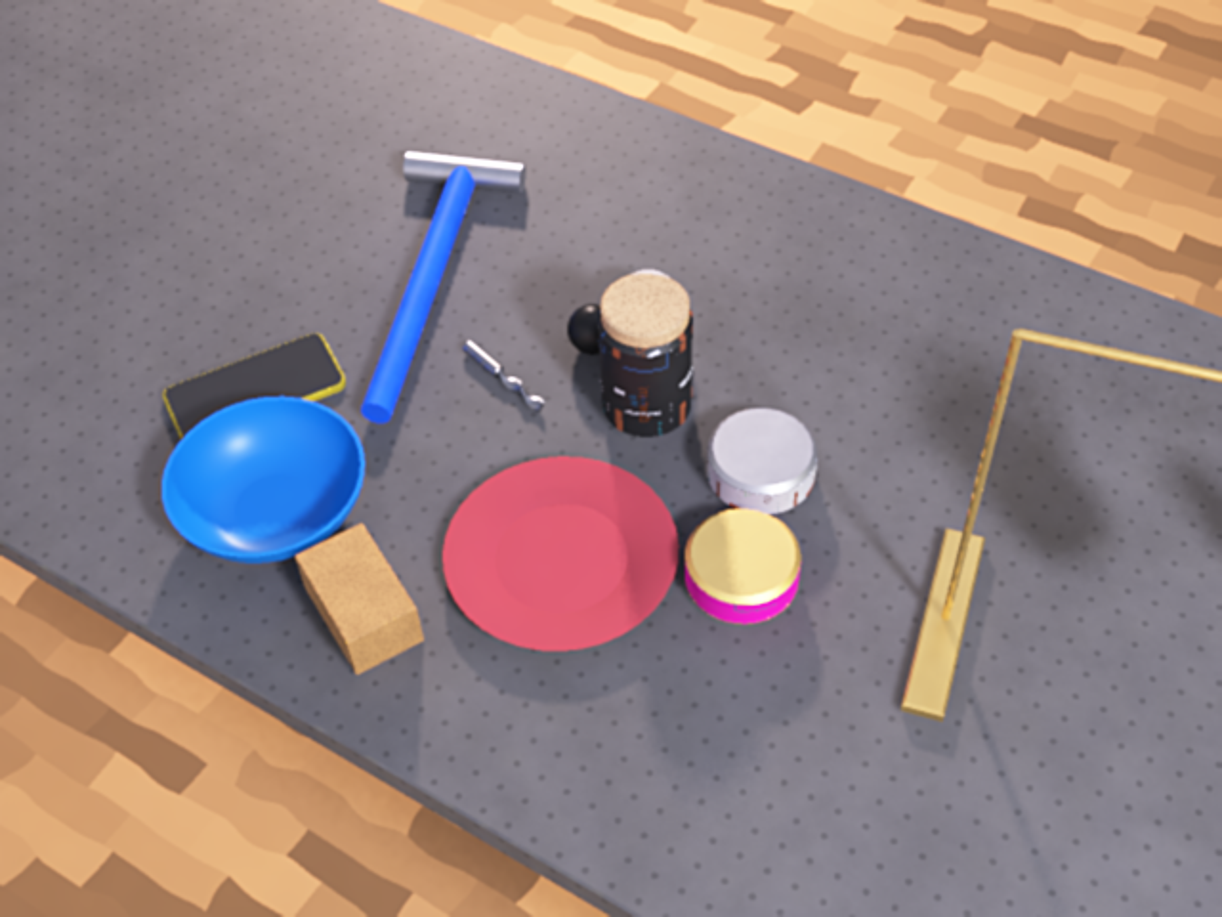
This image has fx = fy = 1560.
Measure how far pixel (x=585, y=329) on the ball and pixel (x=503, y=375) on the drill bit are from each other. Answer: Straight line: 0.078 m.
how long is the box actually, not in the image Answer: Roughly 0.098 m at its longest.
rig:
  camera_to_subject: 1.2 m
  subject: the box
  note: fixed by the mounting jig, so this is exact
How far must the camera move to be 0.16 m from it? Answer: That would be 1.04 m.
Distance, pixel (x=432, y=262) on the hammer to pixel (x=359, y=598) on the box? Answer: It comes to 0.386 m.
